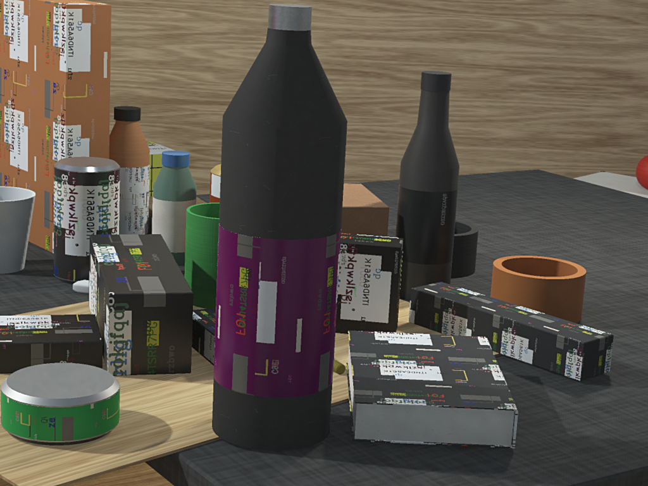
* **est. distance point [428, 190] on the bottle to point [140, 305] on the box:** 372 millimeters.
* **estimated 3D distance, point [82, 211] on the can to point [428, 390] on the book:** 481 millimeters.
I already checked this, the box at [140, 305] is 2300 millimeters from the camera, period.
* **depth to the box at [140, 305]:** 2300 millimeters.
